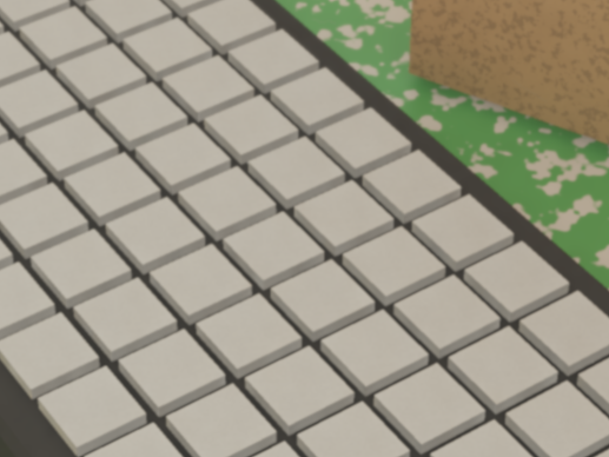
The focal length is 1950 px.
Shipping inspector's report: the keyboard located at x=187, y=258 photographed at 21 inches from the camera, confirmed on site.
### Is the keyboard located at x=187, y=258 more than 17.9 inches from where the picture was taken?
yes

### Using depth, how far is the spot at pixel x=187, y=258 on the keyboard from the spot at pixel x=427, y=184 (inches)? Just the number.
2.9

